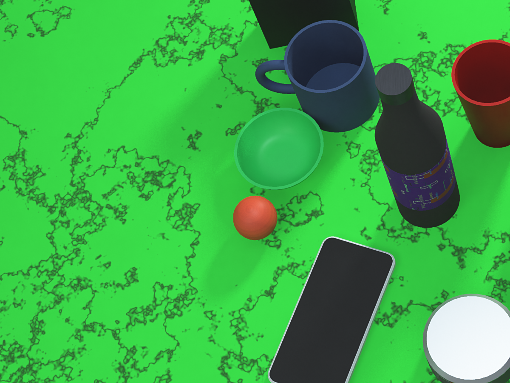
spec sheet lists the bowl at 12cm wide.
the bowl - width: 12cm.
